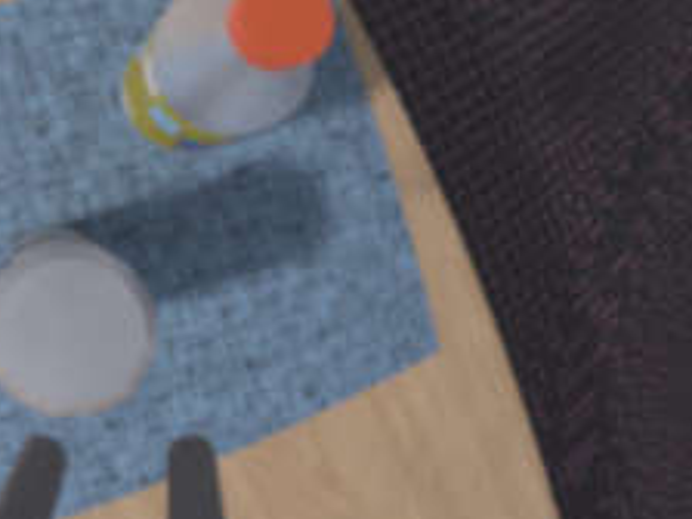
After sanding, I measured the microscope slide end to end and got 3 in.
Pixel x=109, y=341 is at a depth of 7 in.
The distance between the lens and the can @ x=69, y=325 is 7 in.
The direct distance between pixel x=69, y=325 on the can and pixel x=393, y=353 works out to 9 in.
